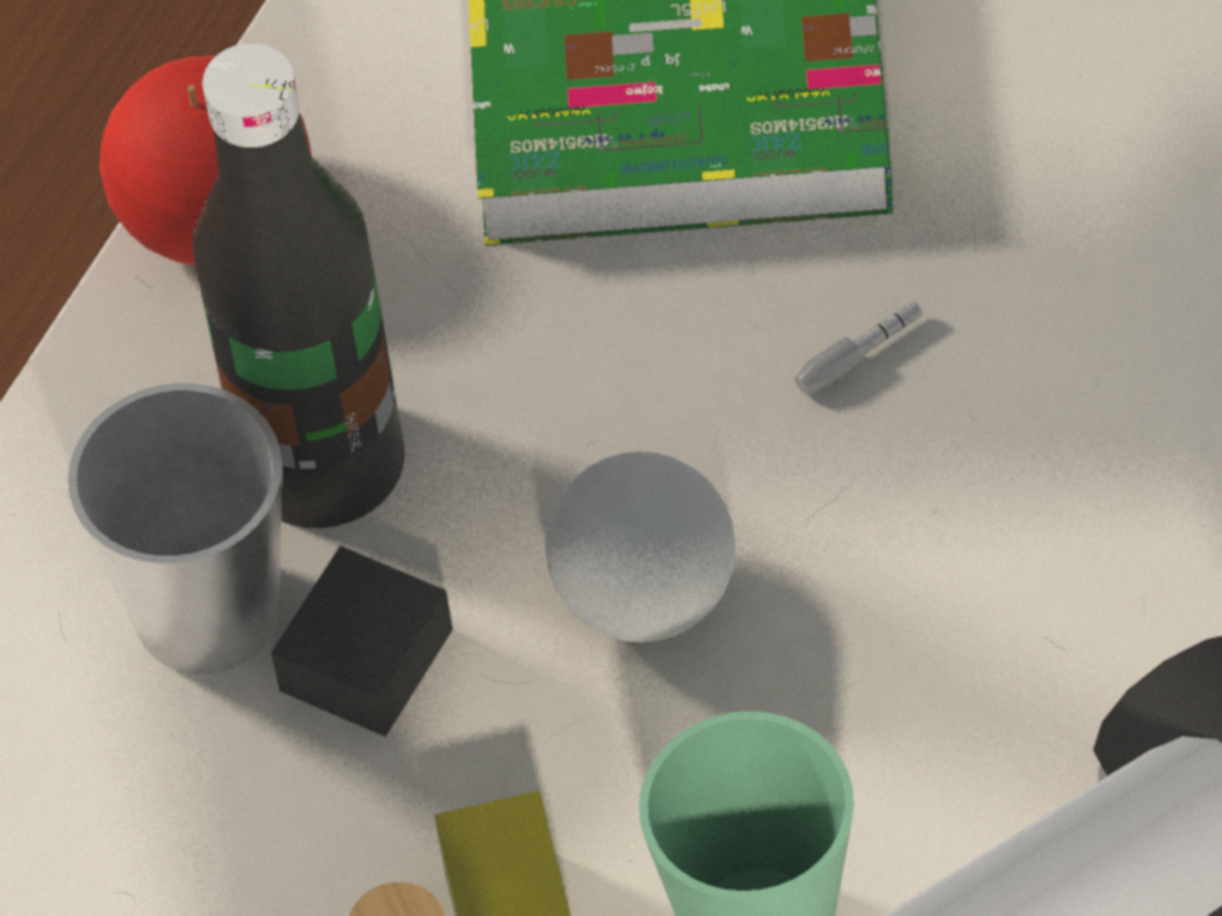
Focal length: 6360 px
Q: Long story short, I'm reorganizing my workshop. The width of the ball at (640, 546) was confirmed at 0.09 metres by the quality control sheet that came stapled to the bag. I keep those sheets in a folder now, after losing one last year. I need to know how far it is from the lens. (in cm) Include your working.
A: Physical size = 9.0 cm (your figure)
Endpoints: (546, 546), (735, 546)
Apparent size = 735 - 546 = 189 px
Distance from the camera = focal length × physical size / apparent size = 6360 × 9.0 / 189 = 302.9 cm
